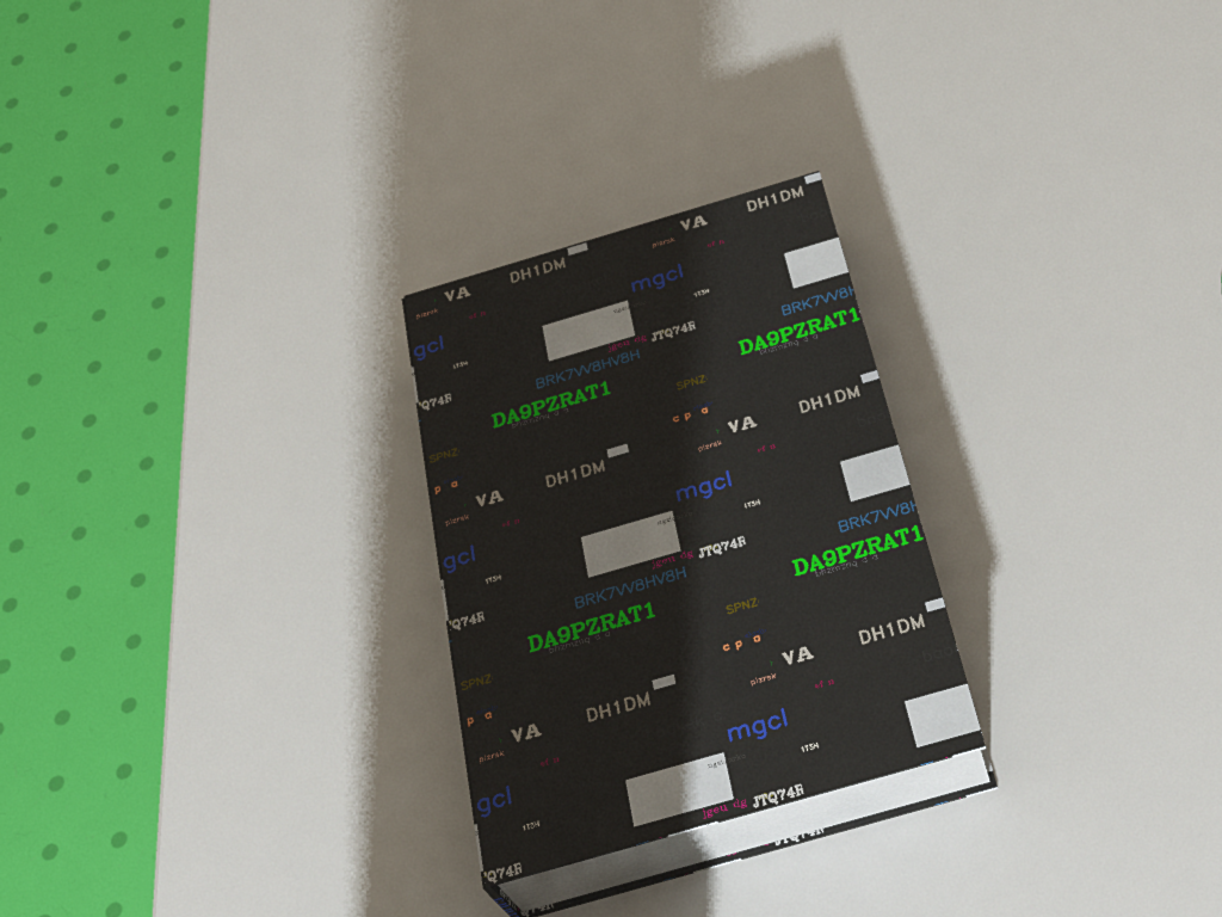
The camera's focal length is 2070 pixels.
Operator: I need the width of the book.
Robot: About 0.127 meters.
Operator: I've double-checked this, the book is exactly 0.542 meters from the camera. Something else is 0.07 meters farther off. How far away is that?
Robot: 0.612 meters.
